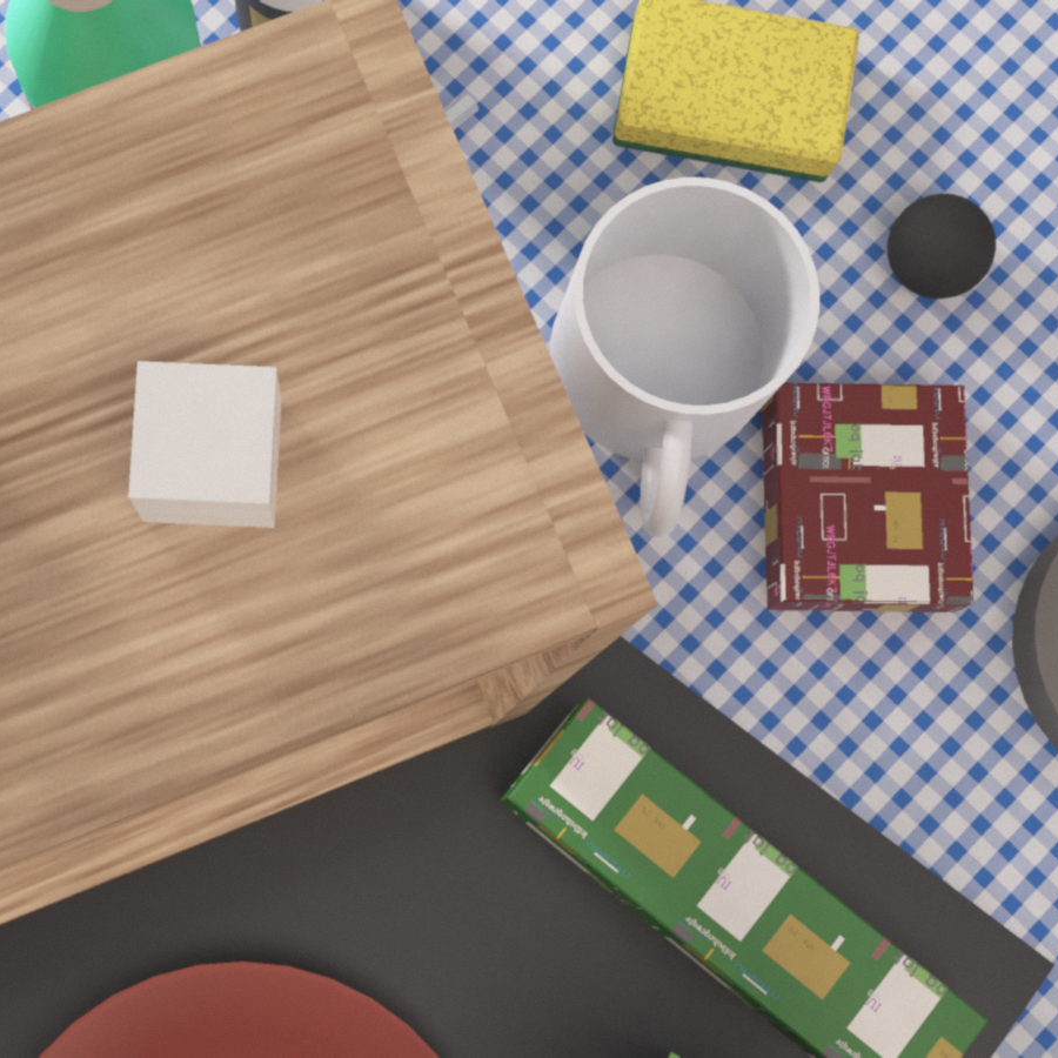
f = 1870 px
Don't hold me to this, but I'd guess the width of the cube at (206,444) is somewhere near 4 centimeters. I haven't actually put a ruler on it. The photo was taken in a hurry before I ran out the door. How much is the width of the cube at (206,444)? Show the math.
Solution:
Distance ~ 37.5 cm
Edges: (133, 441), (278, 447)
Apparent size = sqrt((278 - 133)**2 + (447 - 441)**2) = 145 px
Real size = distance * apparent size / focal length = 37.5 * 145 / 1870 = 2.9 cm
